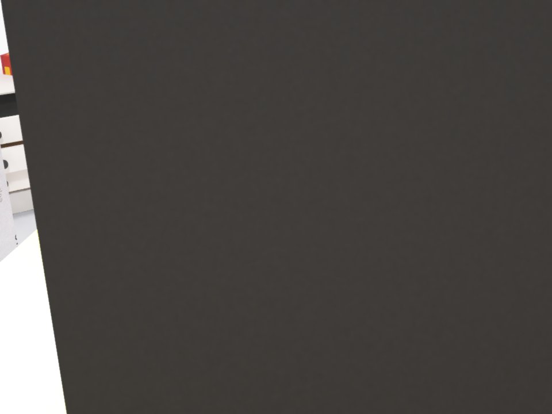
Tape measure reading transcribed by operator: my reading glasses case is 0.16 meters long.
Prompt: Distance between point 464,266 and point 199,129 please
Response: 0.083 meters.

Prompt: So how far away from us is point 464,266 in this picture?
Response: 0.189 meters.

